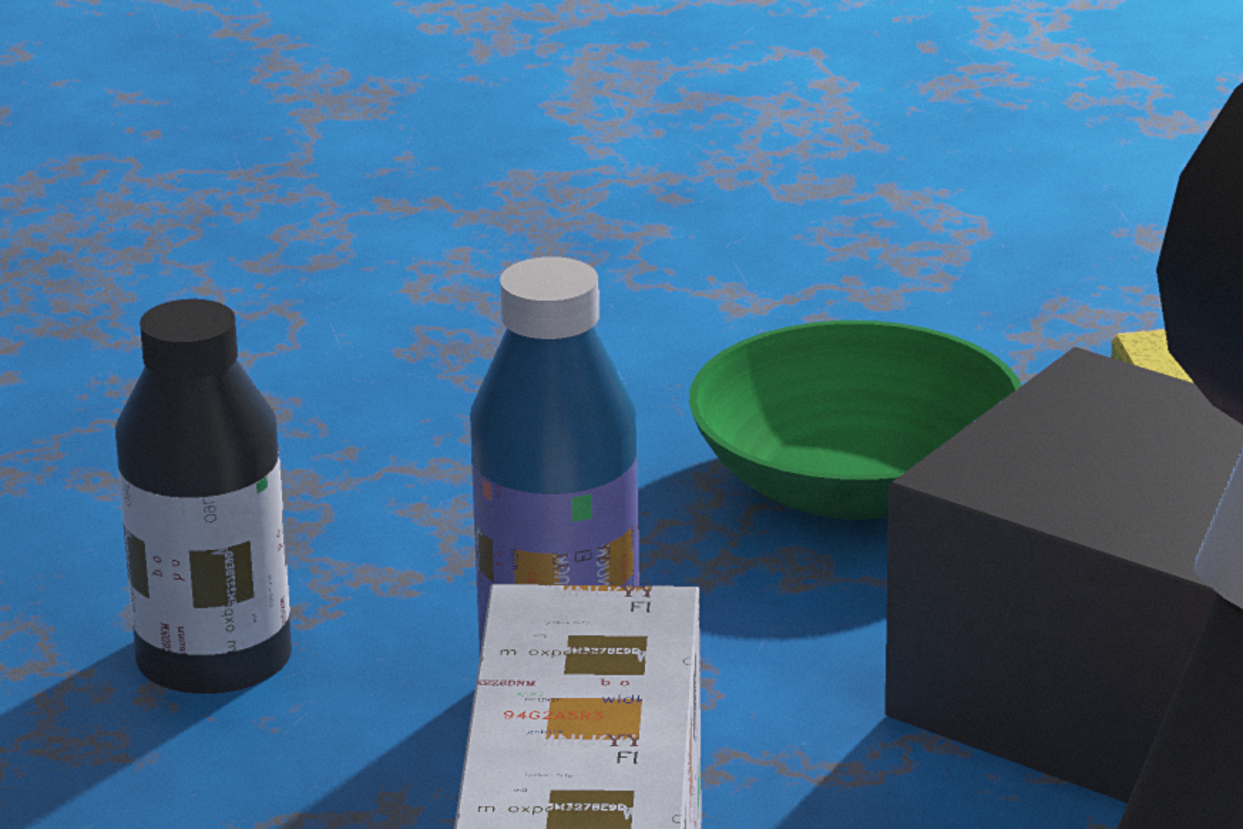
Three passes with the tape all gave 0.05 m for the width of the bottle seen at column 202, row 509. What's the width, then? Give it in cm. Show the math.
Physical span = 5.0 cm (your figure)
So the width is 5.0 cm.
